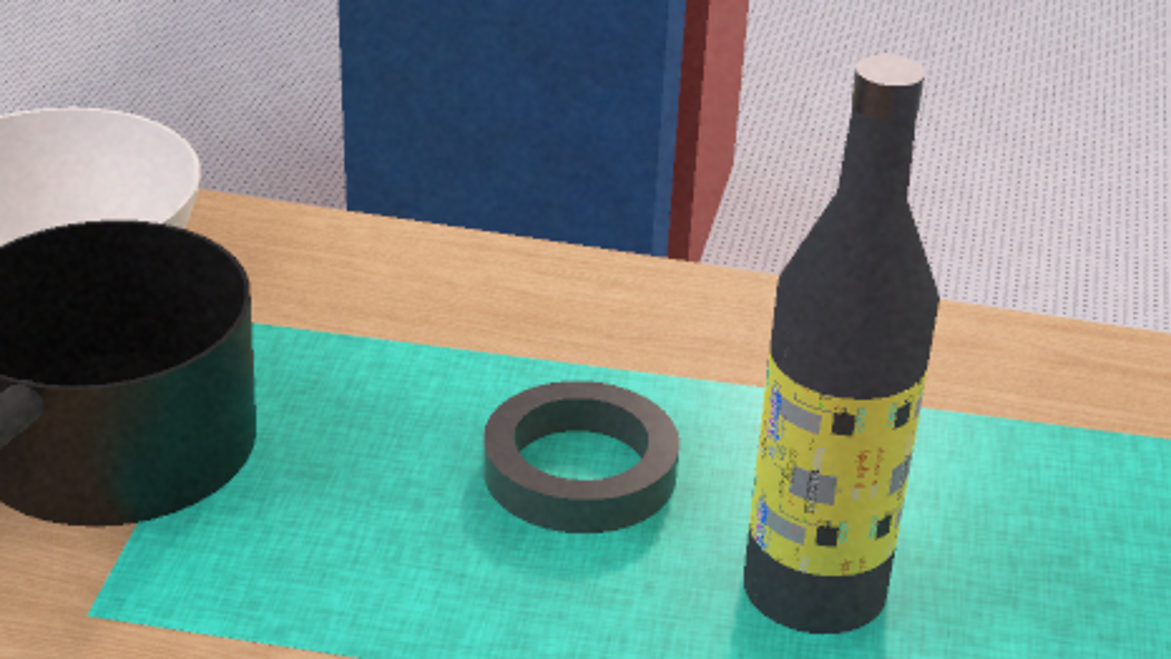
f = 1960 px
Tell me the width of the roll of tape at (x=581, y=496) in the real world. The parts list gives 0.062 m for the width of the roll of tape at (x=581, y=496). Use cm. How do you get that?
Actual size = 6.2 cm (your figure)
So the width is 6.2 cm.
